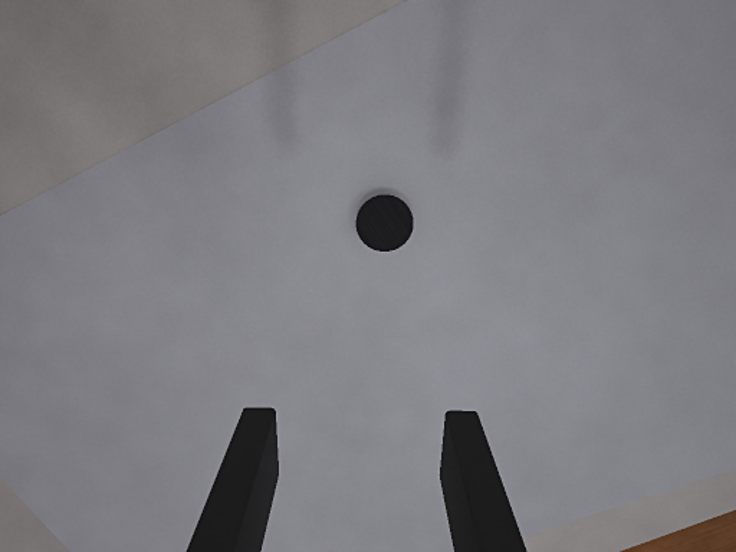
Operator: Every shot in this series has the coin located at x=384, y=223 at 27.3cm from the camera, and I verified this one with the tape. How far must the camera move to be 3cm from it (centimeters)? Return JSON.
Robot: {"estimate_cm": 24.3}
